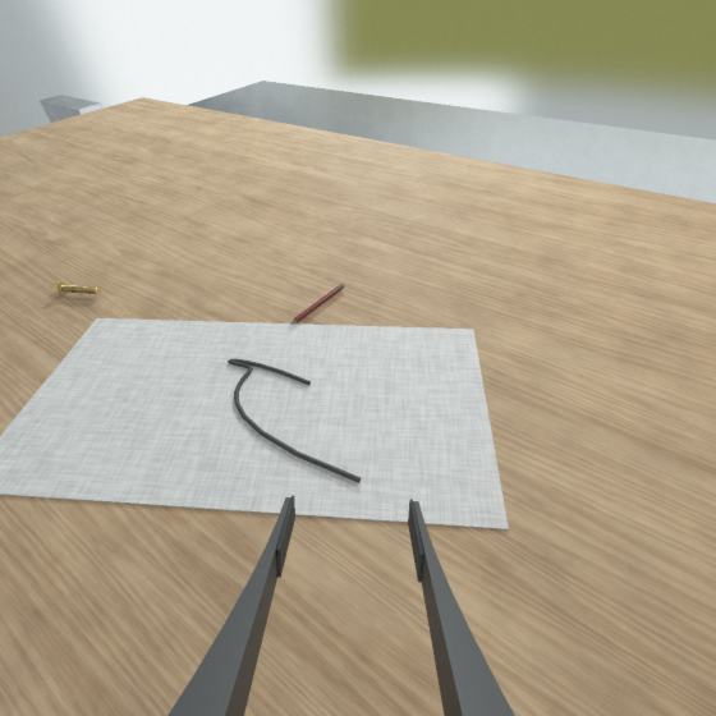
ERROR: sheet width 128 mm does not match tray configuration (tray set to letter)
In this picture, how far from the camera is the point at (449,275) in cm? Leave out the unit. 57.5
